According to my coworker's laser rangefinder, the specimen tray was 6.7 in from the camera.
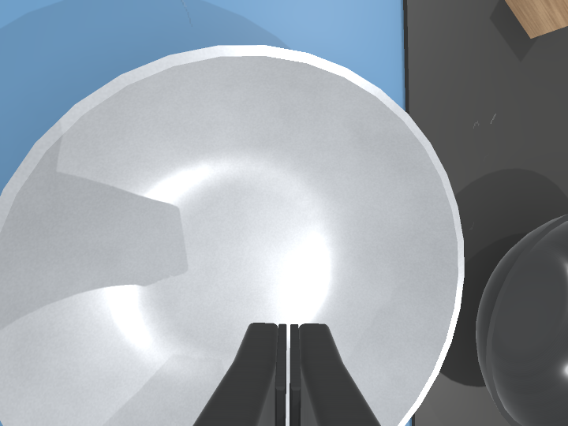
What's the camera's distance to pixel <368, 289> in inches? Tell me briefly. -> The depth is 6.2 in.
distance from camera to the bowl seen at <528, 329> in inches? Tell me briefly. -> 7.8 in from the camera.
